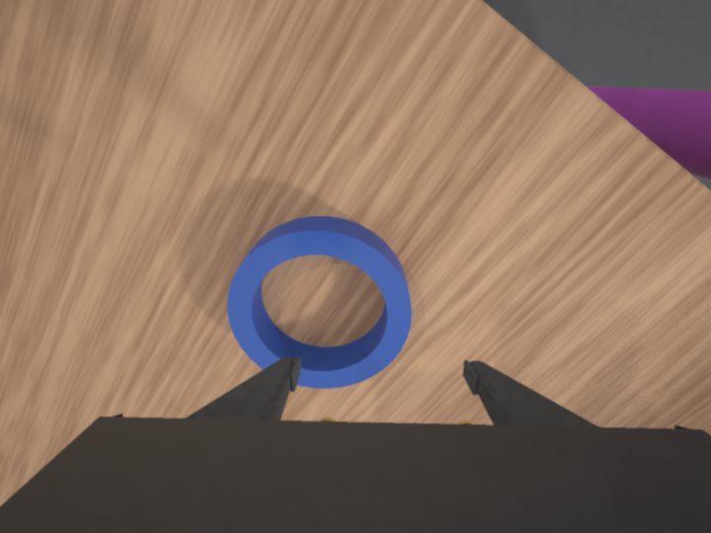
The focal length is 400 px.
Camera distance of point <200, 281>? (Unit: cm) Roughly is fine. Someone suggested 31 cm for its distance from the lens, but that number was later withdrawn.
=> That's 24 cm.
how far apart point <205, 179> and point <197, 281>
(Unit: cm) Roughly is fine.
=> Estimated: 6 cm.
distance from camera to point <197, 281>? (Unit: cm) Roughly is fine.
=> Around 24 cm.
